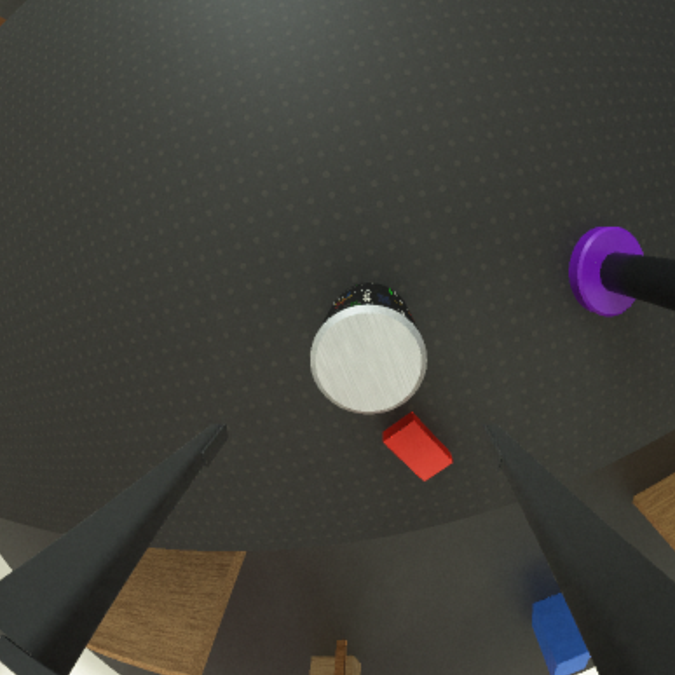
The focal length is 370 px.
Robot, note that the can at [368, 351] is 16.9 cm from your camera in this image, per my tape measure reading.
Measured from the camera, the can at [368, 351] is 16.9 cm away.
